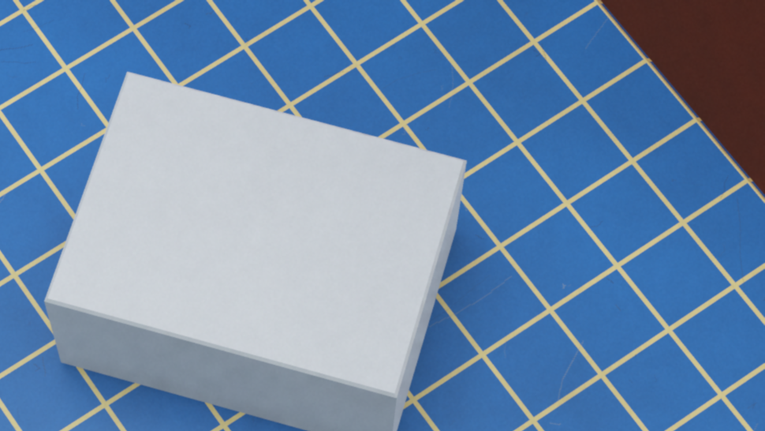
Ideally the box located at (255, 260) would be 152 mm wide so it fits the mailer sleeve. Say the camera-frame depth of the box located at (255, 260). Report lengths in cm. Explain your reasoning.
True size ≈ 9.7 cm
Opposite edges: (77, 210), (432, 308)
Size in the image = sqrt((432 - 77)^2 + (308 - 210)^2) = 368 px
Focal length ≈ 2250 px
Distance from the camera = focal length * true size / size in the image = 2250 * 9.7 / 368 = 59.3 cm
